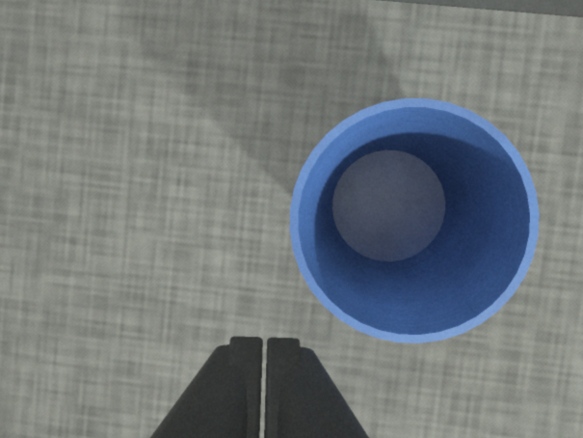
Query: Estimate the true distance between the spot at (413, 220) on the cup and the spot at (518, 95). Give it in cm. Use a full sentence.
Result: The spot at (413, 220) on the cup and the spot at (518, 95) are 7.7 centimetres apart.
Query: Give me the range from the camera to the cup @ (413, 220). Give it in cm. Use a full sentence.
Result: The cup @ (413, 220) is at a depth of 30.5 centimetres.
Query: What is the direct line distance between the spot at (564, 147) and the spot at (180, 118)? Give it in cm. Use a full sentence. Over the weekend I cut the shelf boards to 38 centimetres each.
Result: The straight-line distance between the spot at (564, 147) and the spot at (180, 118) is 18.7 centimetres.
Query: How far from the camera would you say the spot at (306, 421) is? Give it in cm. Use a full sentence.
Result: Seen from the camera, the spot at (306, 421) lies at a depth of 8.8 centimetres.
